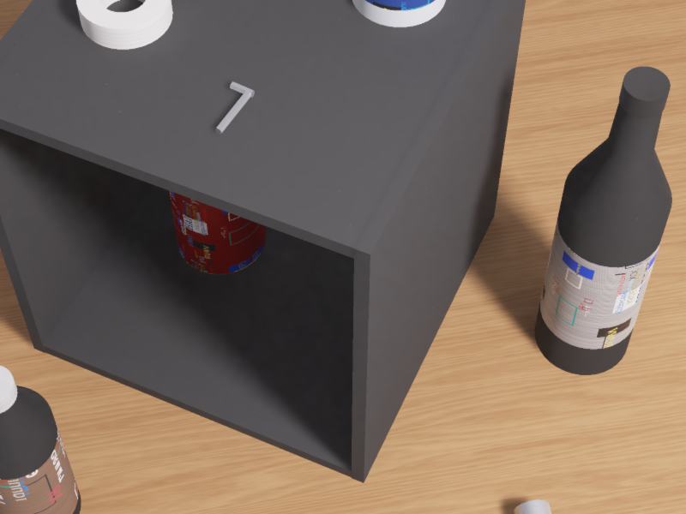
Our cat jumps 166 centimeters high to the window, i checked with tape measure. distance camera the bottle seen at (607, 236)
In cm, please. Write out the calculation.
Physical span ~ 7.5 cm
Opposite edges: (560, 204), (662, 235)
Span in pixels = sqrt((662 - 560)**2 + (235 - 204)**2) = 107 px
Focal length ~ 1410 px
Distance = focal length * physical span / span in pixels = 1410 * 7.5 / 107 = 98.8 cm
